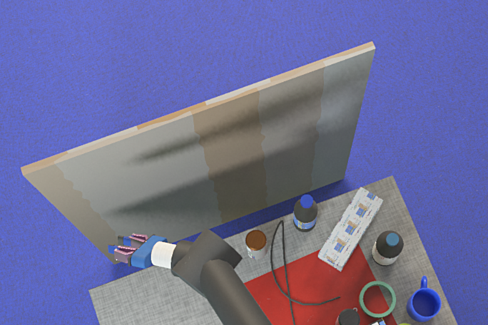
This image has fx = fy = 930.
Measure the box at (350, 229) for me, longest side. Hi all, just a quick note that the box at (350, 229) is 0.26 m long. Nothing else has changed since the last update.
0.26 m

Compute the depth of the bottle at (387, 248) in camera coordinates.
About 2.77 m

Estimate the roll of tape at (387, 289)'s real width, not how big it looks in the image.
About 0.12 m

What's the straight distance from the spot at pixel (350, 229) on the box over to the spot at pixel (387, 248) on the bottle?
About 0.17 m

